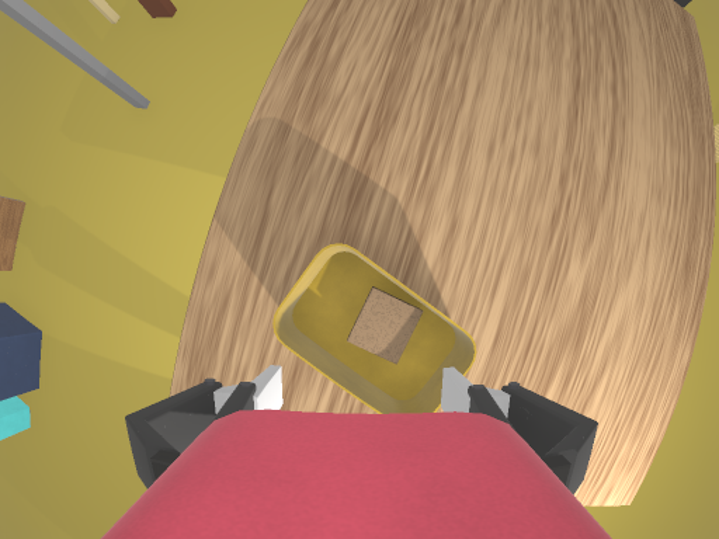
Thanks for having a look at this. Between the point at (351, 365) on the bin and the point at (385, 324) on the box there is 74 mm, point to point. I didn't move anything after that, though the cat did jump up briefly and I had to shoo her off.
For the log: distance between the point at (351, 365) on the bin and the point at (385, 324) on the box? 74 mm
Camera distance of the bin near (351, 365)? about 402 mm
